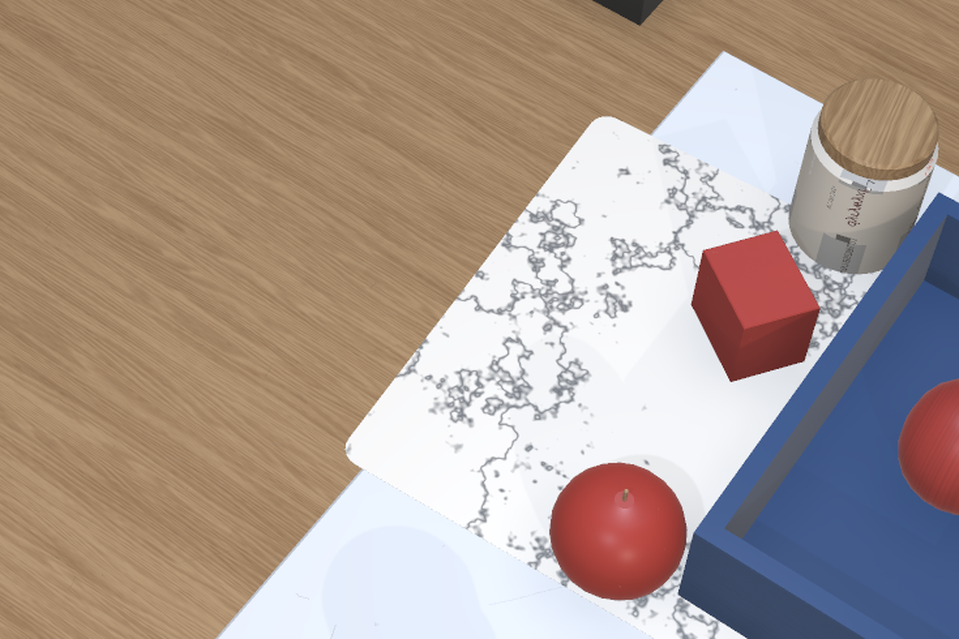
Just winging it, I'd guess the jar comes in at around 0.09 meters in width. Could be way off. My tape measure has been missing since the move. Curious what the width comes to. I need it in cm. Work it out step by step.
Distance ~ 140.7 cm
Opposite edges: (804, 156), (924, 196)
Span in the image = sqrt((924 - 804)**2 + (196 - 156)**2) = 126 px
Focal length ~ 2240 px
Physical span = distance * span in the image / focal length = 140.7 * 126 / 2240 = 7.9 cm
